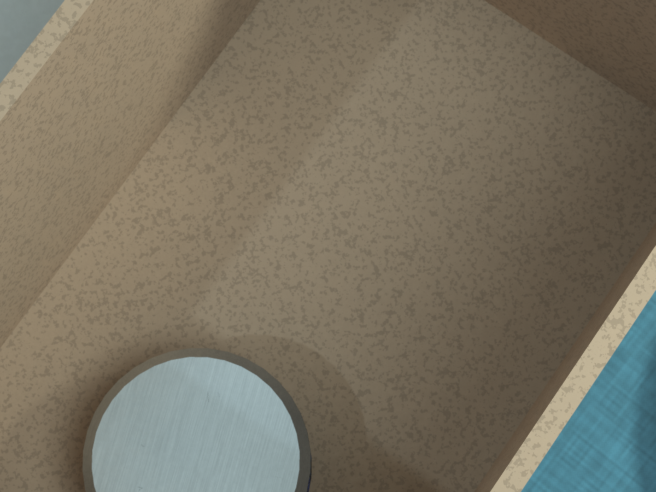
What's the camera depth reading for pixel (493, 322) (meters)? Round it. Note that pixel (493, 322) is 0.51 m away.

Depth: 0.51 m.

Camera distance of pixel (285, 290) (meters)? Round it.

0.51 m.

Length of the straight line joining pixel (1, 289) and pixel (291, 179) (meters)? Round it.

It comes to 0.1 m.

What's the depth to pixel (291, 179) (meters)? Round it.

Depth: 0.52 m.

